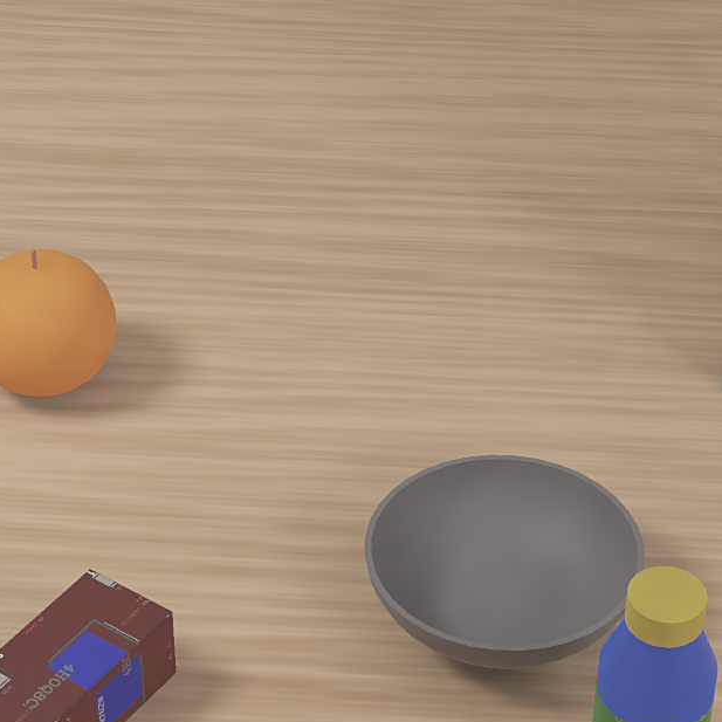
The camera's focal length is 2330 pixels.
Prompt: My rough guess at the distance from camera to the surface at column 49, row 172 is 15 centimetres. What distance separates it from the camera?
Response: 129.7 centimetres

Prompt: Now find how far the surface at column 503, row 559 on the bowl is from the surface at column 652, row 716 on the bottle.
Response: 18.7 centimetres

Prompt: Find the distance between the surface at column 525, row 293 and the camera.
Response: 121.6 centimetres

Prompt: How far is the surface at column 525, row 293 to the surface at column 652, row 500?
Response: 16.7 centimetres

